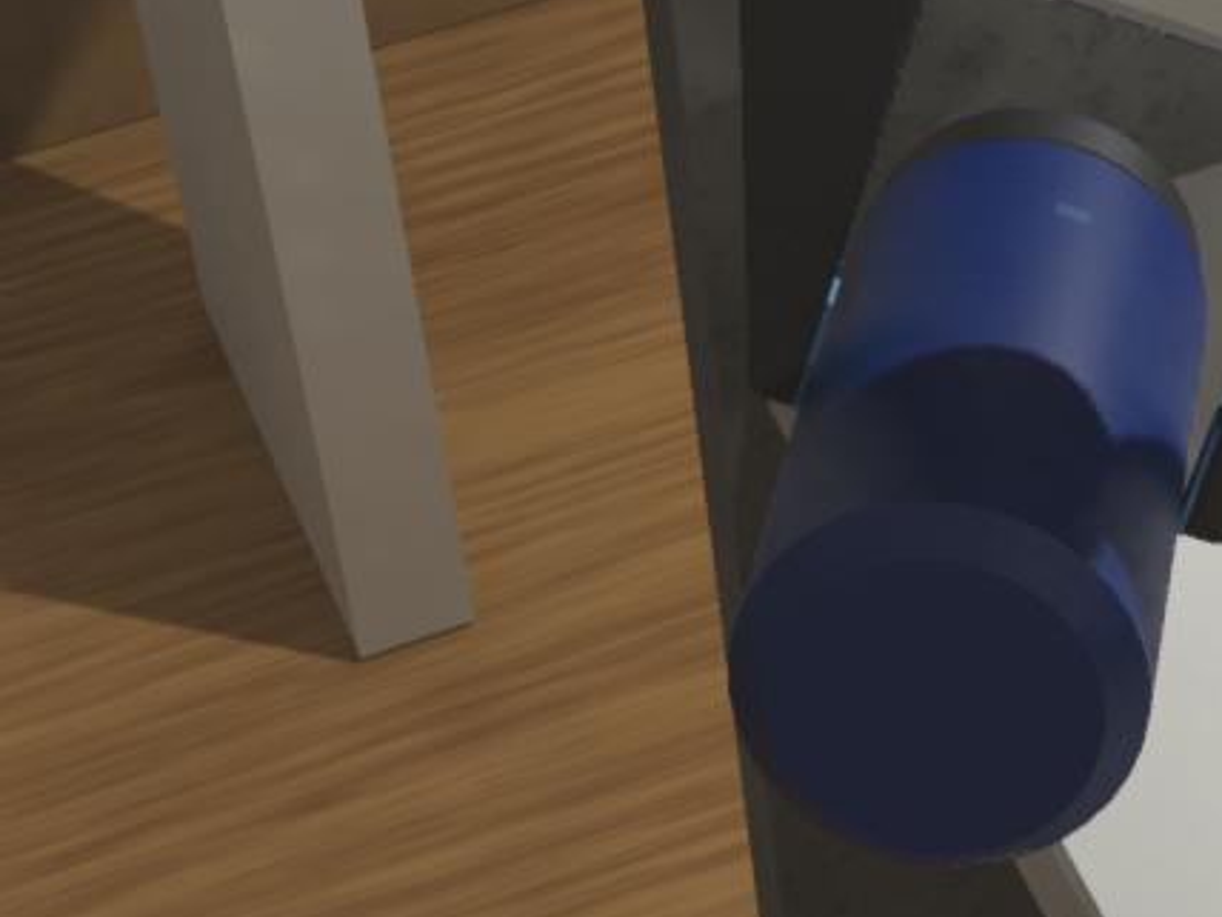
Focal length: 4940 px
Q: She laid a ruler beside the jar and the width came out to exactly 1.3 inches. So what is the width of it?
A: 1.3 inches
